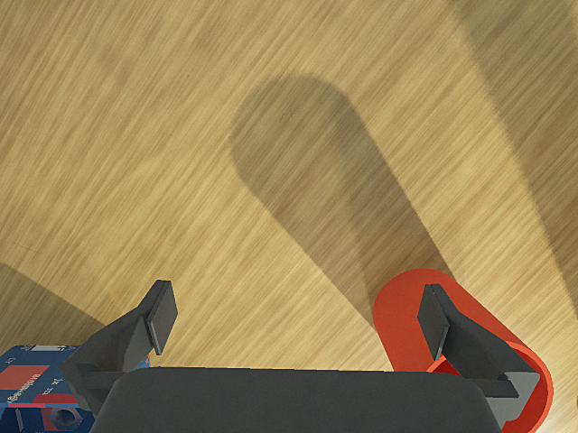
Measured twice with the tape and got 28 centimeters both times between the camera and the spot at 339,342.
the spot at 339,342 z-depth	28 centimeters
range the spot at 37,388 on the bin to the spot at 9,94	19.8 centimeters
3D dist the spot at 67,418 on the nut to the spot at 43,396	8 centimeters
